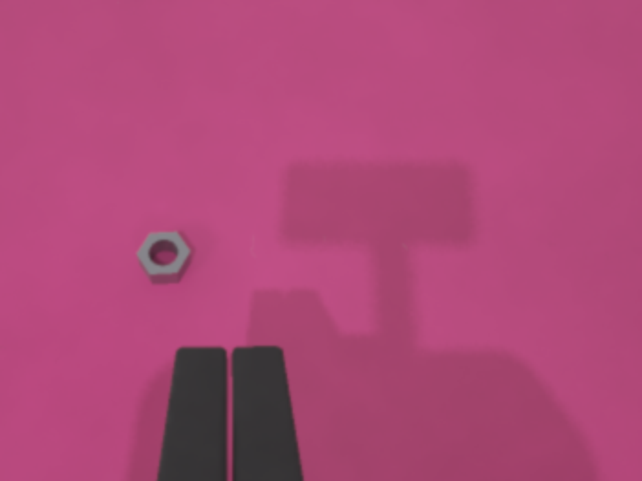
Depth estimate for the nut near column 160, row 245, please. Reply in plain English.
Around 29 centimetres.
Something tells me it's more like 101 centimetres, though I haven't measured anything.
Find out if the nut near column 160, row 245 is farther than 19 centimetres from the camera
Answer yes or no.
Yes
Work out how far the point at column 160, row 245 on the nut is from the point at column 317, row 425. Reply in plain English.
Just about 10 centimetres.
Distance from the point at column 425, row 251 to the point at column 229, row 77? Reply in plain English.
I get 13 centimetres.
